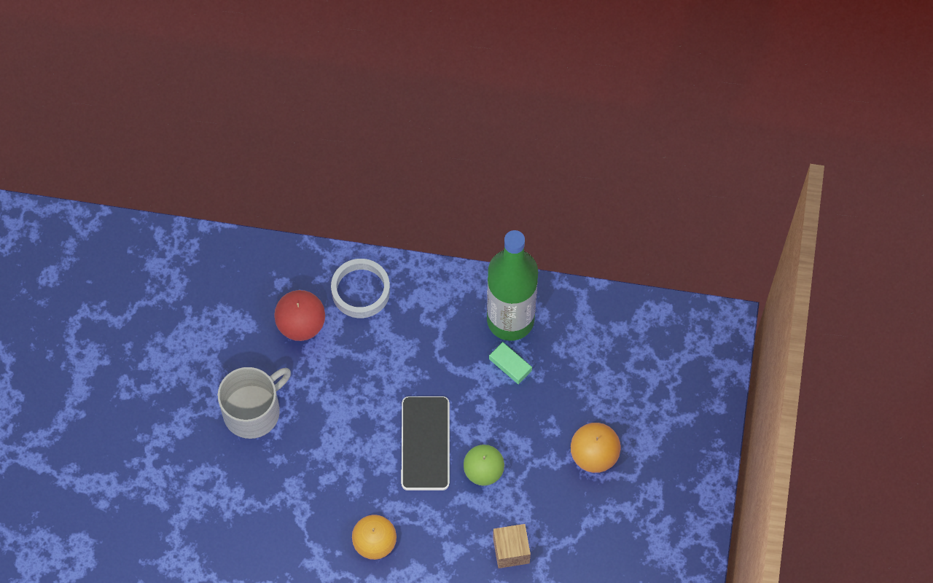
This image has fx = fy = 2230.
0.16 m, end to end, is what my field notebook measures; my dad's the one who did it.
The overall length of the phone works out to 0.15 m.
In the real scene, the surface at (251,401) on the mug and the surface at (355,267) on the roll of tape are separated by 0.28 m, point to point.
